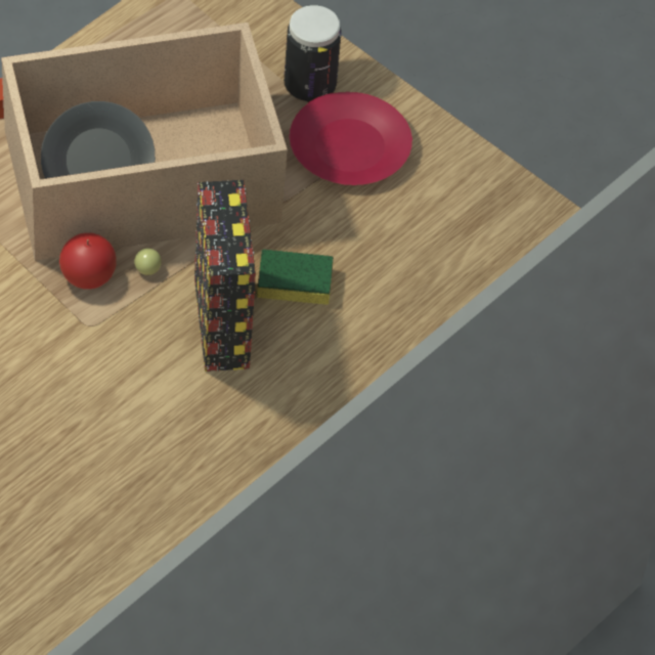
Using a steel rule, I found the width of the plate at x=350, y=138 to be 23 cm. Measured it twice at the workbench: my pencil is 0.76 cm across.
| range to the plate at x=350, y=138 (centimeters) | 552 |
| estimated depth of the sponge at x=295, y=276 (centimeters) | 528 |
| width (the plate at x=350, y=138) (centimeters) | 23 |
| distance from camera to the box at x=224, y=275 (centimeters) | 498 |
